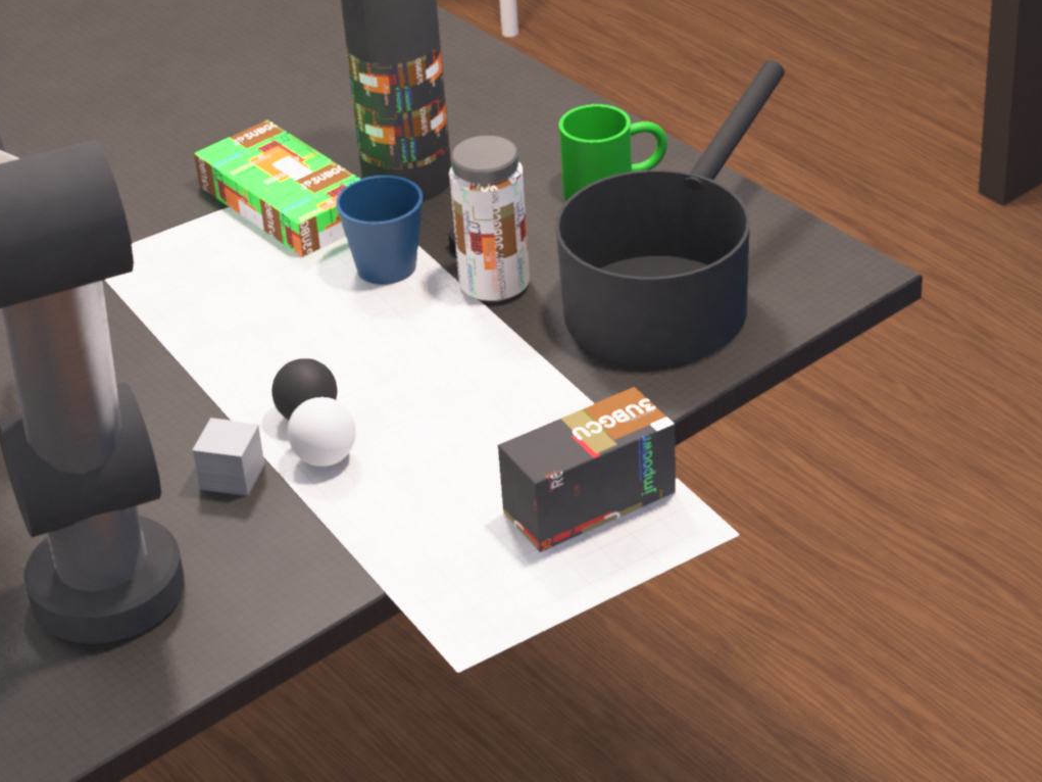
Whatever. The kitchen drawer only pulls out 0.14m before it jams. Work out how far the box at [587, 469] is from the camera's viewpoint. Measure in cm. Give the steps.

True size: about 9.2 cm
Opposite edges: (566, 416), (611, 521)
Size in pixels = sqrt((611 - 566)^2 + (521 - 416)^2) = 114 px
Focal length: about 2400 px
Depth = focal length * true size / size in pixels = 2400 * 9.2 / 114 = 193.7 cm
